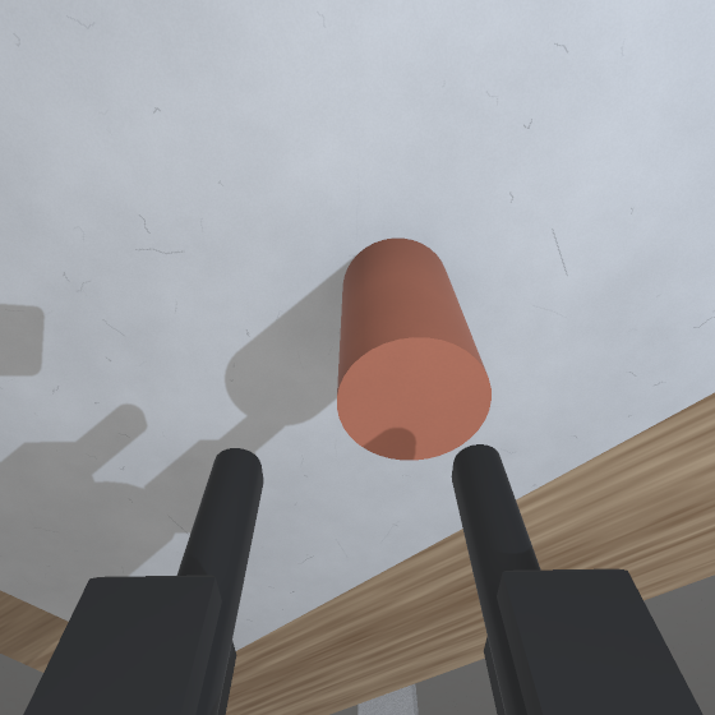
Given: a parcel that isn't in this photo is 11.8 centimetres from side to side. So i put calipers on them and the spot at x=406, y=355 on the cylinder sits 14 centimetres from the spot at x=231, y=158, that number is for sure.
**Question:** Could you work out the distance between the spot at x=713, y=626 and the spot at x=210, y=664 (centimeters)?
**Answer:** about 349.4 centimetres

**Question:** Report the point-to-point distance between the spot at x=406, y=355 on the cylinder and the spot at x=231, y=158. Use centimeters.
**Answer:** 14 centimetres

